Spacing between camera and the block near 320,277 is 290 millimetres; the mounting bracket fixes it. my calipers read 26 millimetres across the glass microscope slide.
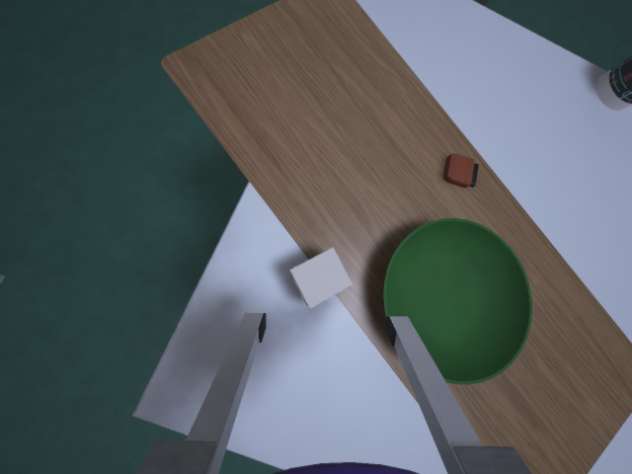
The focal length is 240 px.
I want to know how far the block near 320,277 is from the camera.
290 millimetres
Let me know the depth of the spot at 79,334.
1186 millimetres
